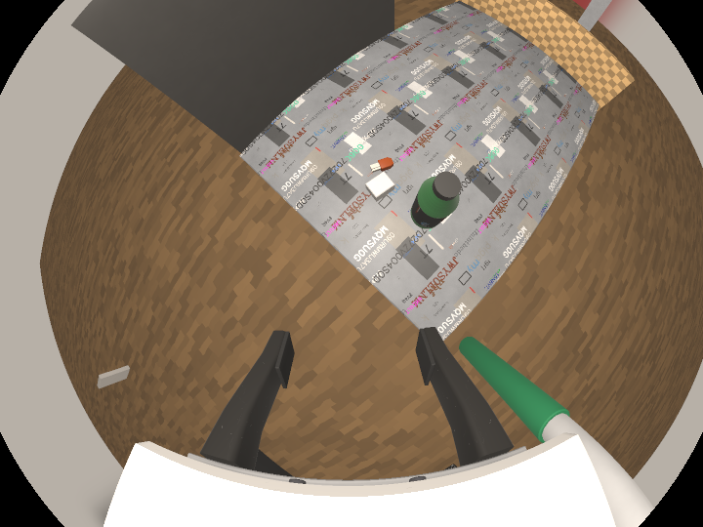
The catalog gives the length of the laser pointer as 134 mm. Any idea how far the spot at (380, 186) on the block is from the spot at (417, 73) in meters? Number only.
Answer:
0.287
